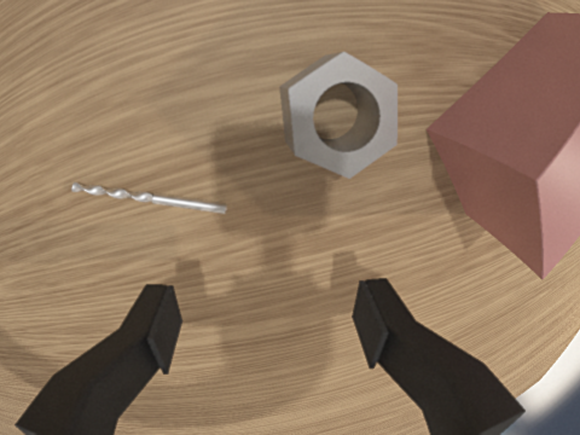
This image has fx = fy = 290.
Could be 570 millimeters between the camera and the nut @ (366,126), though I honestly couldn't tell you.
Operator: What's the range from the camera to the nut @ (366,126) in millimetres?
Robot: 103
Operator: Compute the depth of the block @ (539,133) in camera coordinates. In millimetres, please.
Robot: 70
